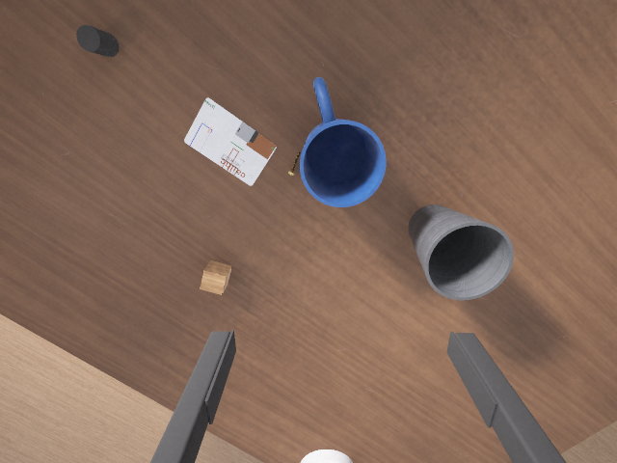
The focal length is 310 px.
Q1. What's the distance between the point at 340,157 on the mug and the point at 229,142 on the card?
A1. approx. 12 cm

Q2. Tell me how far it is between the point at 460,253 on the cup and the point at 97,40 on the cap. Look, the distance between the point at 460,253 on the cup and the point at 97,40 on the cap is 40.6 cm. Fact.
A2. 40.6 cm

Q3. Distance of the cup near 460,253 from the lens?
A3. approx. 33.5 cm

